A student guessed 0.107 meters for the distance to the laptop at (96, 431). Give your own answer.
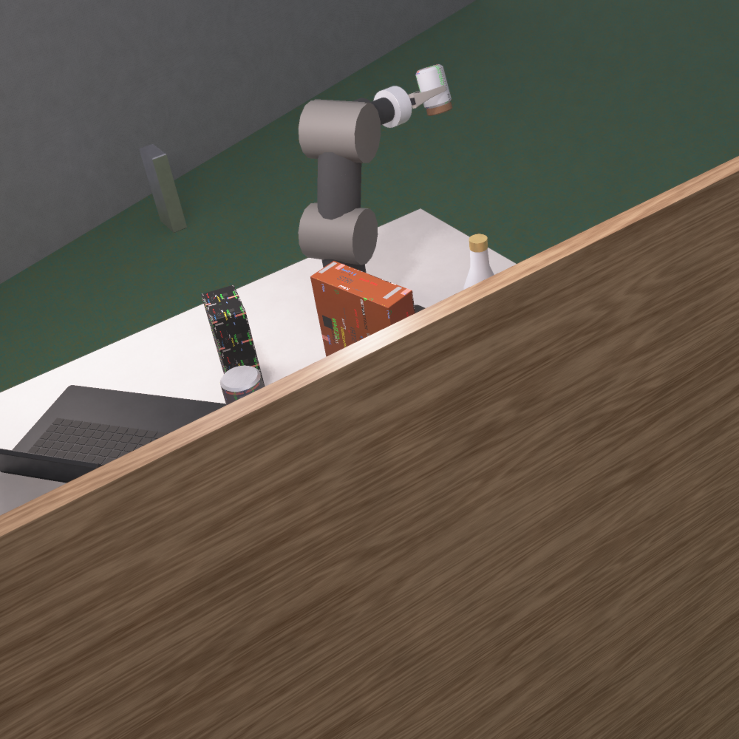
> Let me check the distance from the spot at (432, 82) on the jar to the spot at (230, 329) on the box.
The distance is about 0.778 meters.
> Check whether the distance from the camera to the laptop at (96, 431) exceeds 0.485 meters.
Yes.
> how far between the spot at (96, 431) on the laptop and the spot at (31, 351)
About 2.065 meters, straight-line.
